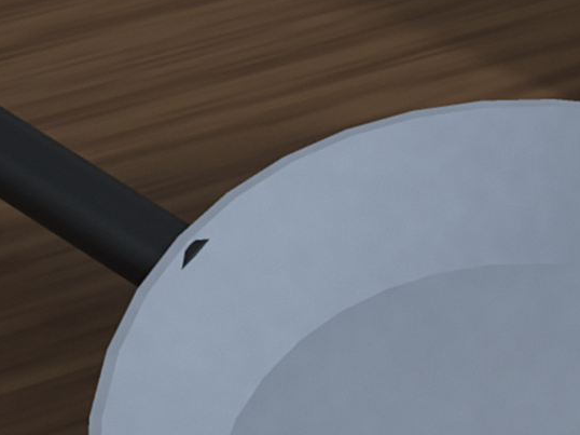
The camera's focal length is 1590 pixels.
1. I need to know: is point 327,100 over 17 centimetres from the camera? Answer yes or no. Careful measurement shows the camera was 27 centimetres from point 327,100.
Yes.
